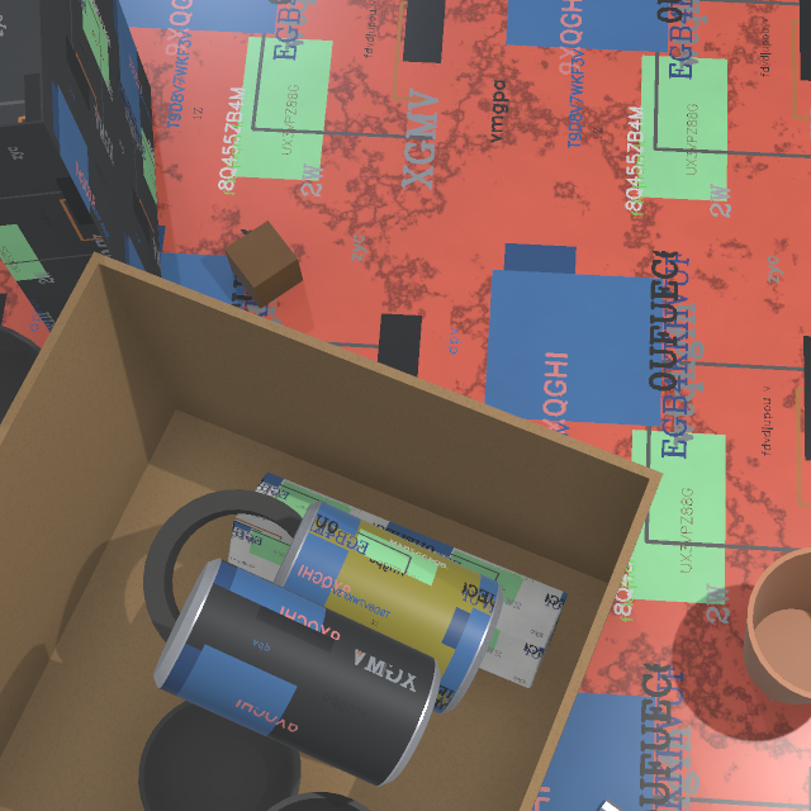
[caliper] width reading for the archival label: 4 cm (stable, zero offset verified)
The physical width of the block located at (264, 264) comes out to 4 cm.
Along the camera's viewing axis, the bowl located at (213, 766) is 91 cm out.
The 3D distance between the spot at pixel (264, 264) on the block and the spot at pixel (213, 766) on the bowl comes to 31 cm.
